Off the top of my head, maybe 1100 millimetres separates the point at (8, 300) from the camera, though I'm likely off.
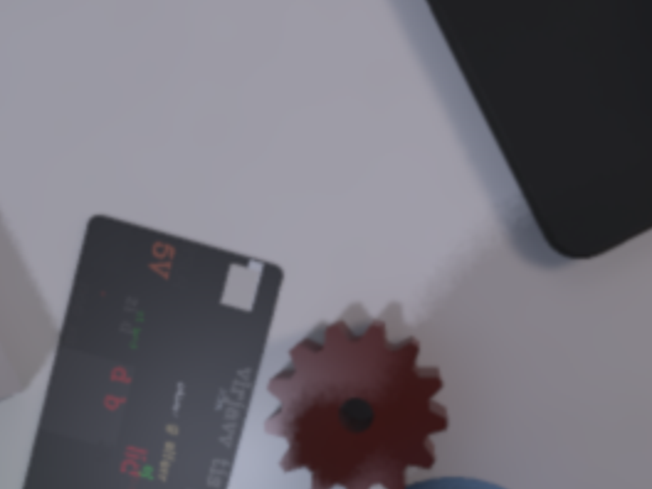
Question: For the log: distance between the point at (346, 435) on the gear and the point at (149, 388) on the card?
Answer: The Euclidean distance from the point at (346, 435) on the gear to the point at (149, 388) on the card measures 59 millimetres.

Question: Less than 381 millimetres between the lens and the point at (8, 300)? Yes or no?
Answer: yes

